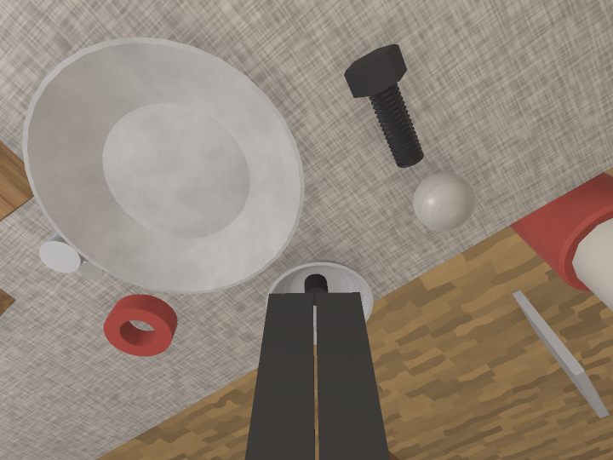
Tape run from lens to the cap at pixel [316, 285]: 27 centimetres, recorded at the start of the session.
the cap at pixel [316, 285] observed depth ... 27 centimetres
